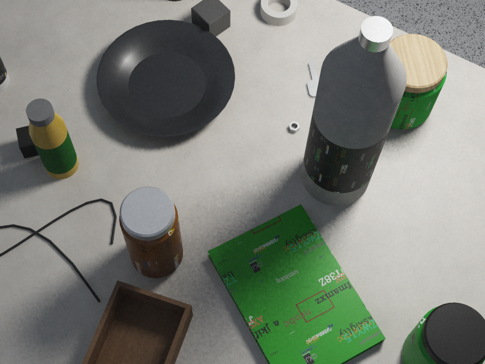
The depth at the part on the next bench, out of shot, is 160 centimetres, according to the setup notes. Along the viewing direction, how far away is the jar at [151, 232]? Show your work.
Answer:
True size: about 6.1 cm
Edges: (125, 240), (178, 223)
Size in the image = sqrt((178 - 125)^2 + (240 - 223)^2) = 56 px
Focal length: about 790 px
Distance = focal length * true size / size in the image = 790 * 6.1 / 56 = 86.1 cm
